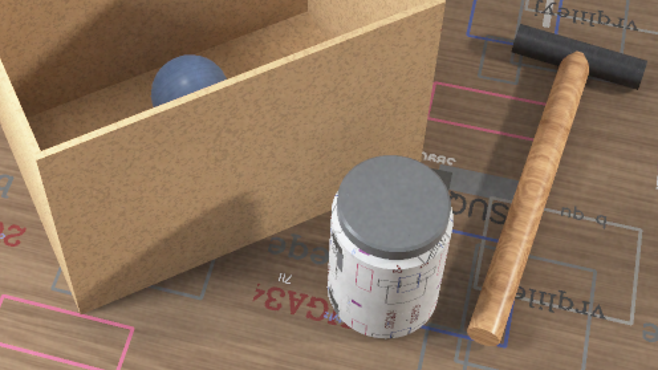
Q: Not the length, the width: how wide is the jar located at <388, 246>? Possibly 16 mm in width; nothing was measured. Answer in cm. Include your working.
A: Depth: about 87.2 cm
Endpoints: (331, 243), (447, 249)
Size in pixels = sqrt((447 - 331)^2 + (249 - 243)^2) = 116 px
Focal length: about 1250 px
Real size = depth * size in pixels / focal length = 87.2 * 116 / 1250 = 8.1 cm
